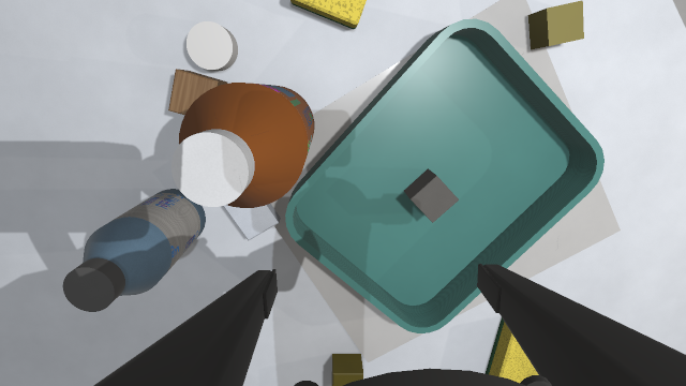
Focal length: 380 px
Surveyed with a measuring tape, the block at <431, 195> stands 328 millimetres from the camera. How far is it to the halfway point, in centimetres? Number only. 16.4
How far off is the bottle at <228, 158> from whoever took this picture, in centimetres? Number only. 14.8
